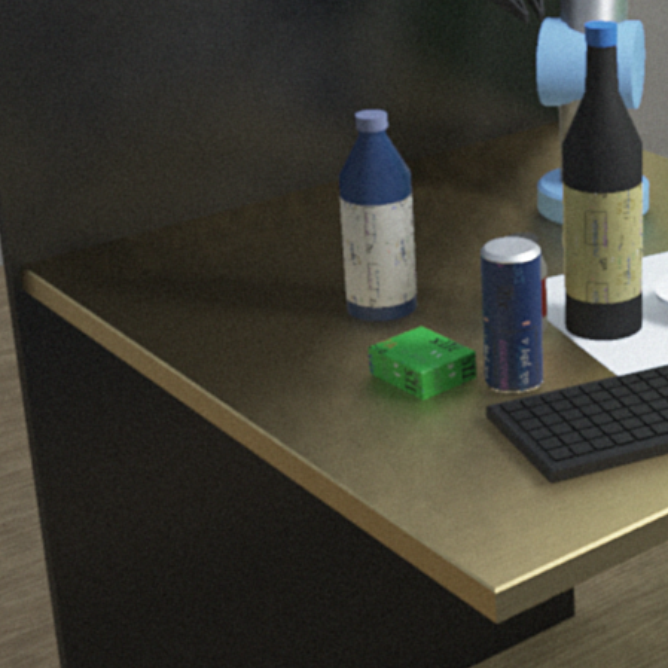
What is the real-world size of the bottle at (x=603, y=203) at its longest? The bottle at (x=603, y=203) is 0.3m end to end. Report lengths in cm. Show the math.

True size = 30.0 cm (as stated)
No estimate is needed, so the answer is 30.0 cm.
